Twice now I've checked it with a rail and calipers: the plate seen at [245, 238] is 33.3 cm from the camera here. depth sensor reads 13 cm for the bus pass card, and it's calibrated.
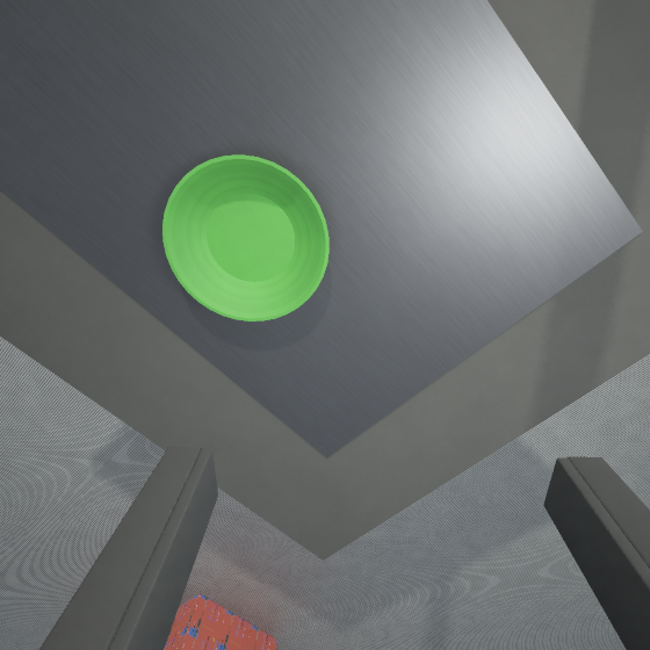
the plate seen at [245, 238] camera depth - 33.3 cm
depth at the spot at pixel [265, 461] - 44 cm
